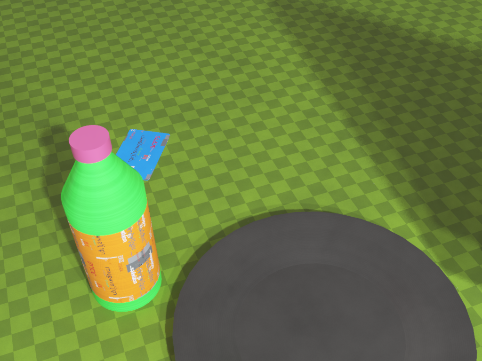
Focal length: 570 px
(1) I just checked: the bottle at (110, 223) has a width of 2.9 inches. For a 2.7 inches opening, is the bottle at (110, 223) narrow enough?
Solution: No.
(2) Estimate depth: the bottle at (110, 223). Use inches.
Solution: 19.9 inches.
